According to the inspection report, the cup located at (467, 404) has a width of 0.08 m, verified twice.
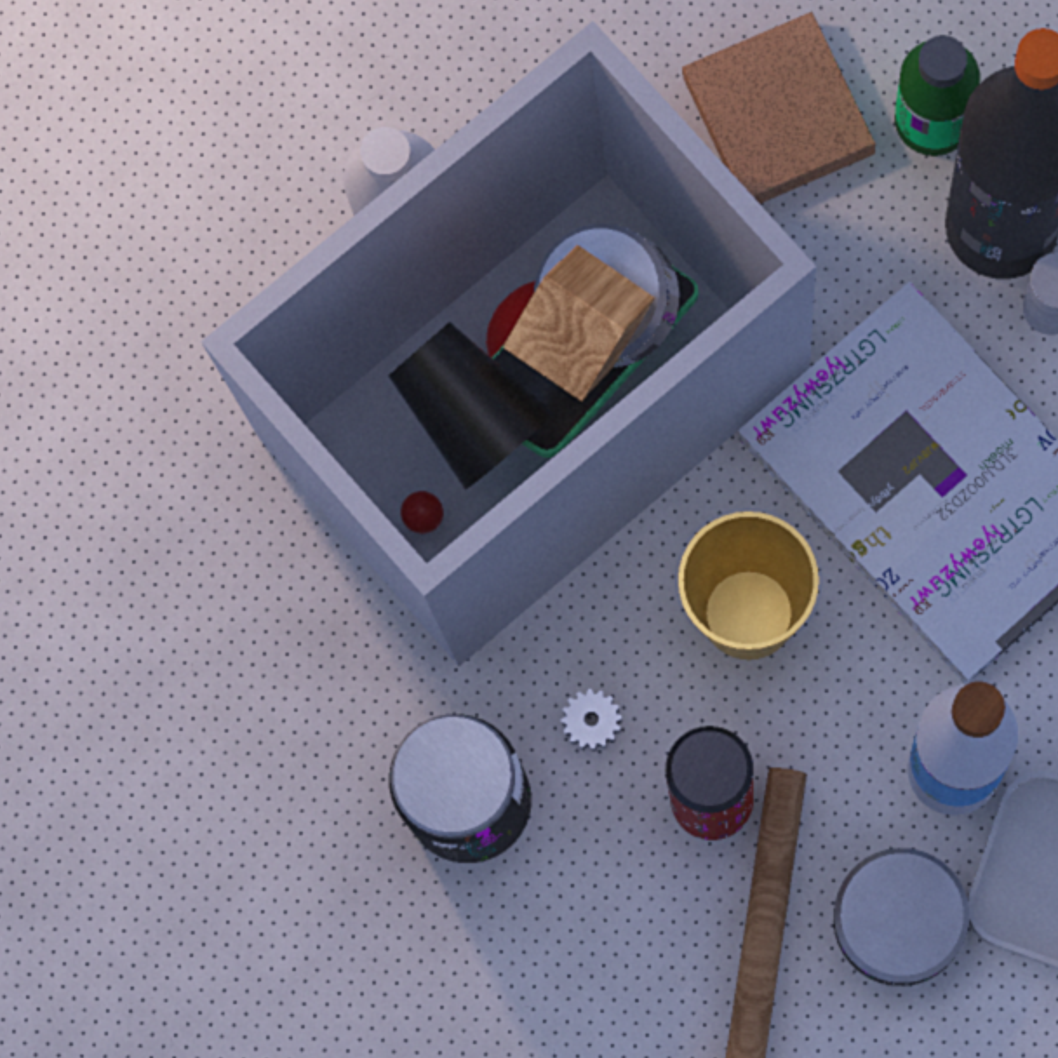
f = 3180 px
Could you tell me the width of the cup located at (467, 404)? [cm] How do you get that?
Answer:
Real size ~ 8.0 cm (from the question)
Answer: 8.0 cm
